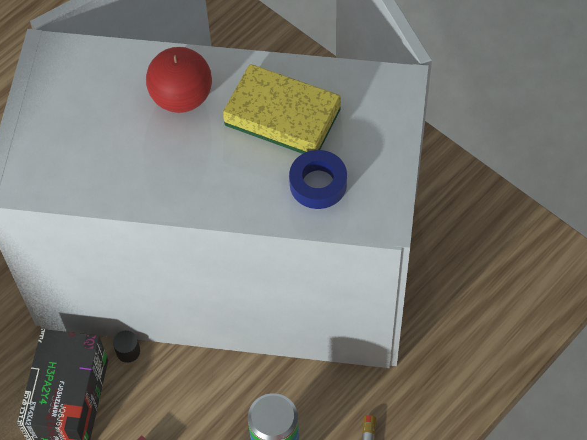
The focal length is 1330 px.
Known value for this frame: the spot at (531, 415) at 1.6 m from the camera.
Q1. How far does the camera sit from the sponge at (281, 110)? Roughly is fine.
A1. 1 m

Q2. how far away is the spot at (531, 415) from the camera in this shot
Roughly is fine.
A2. 1.6 m

